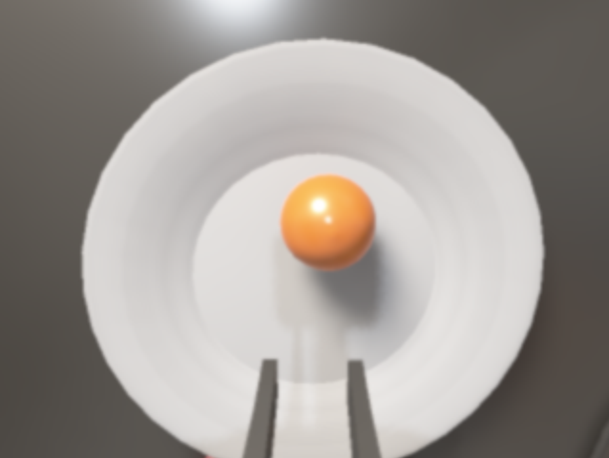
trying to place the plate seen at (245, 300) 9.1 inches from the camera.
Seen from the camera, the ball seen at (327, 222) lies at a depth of 6.6 inches.
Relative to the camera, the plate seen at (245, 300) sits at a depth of 8.4 inches.
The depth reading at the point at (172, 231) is 7.9 inches.
